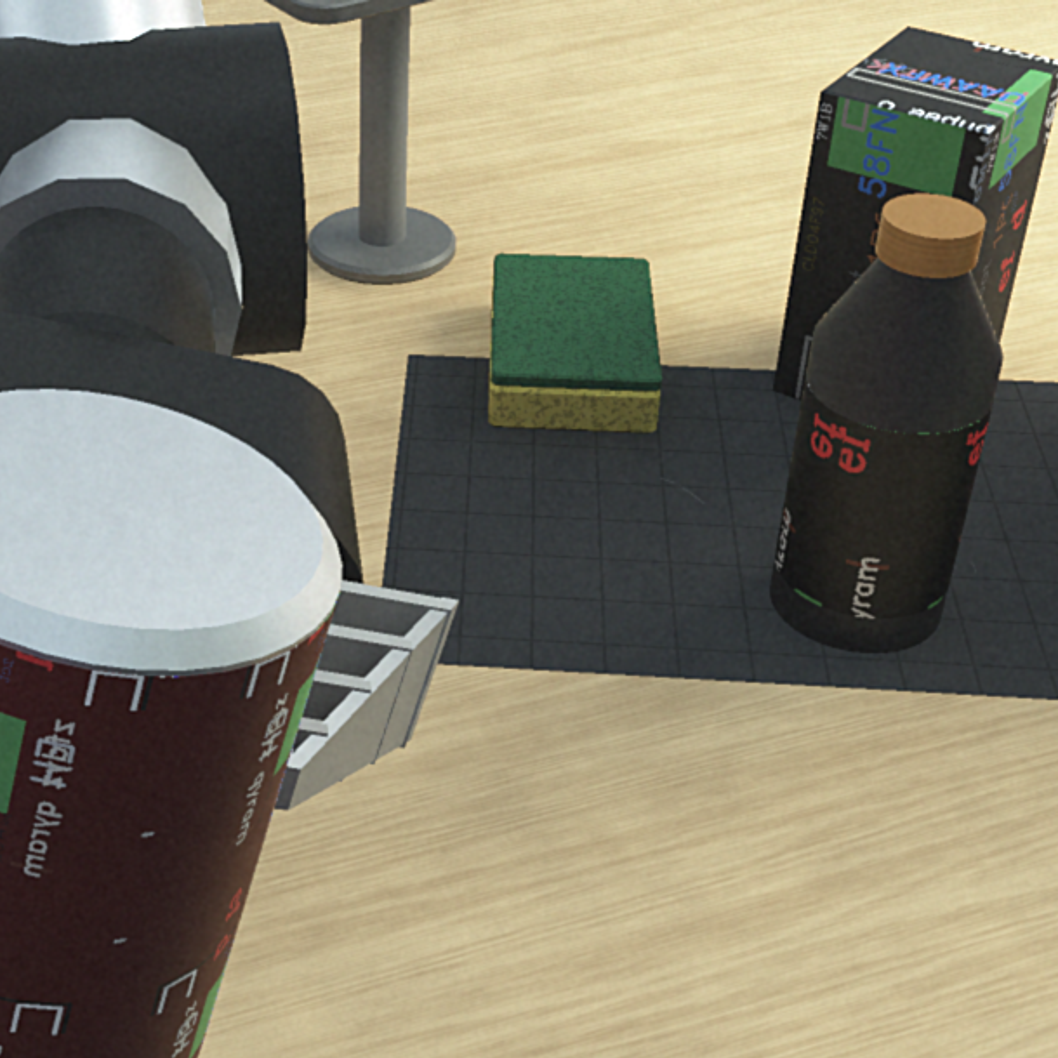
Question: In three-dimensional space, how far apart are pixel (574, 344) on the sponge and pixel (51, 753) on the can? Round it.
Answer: Roughly 52 centimetres in a straight line.

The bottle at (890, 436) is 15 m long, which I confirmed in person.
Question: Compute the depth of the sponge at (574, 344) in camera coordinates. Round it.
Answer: About 75 centimetres.

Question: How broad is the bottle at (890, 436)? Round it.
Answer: Something like 6 centimetres.

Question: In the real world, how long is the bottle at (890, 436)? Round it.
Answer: Roughly 15 centimetres. The 15 m figure must have the wrong number or unit.

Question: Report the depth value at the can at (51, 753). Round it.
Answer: 27 centimetres, roughly.

